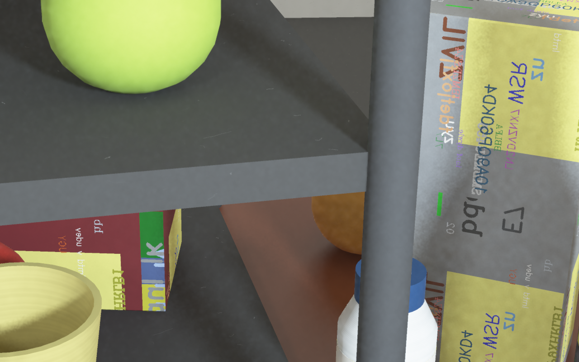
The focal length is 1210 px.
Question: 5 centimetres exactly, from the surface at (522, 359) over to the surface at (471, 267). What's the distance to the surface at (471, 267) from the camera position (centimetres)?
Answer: 54 centimetres

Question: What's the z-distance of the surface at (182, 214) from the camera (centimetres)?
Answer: 71 centimetres

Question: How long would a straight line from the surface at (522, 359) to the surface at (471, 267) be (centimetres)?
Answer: 5 centimetres

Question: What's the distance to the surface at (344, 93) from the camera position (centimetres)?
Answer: 44 centimetres

